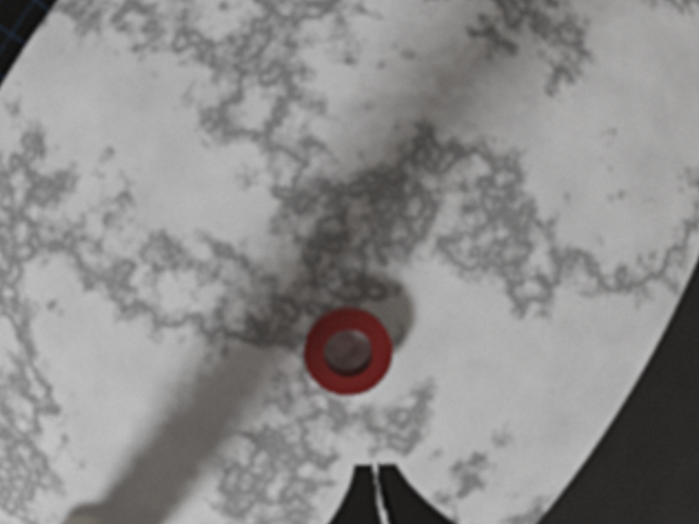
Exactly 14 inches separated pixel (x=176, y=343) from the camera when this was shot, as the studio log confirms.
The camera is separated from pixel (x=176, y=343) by 14 inches.
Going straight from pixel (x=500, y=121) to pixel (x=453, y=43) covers 3 inches.
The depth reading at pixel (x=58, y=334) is 13.8 inches.
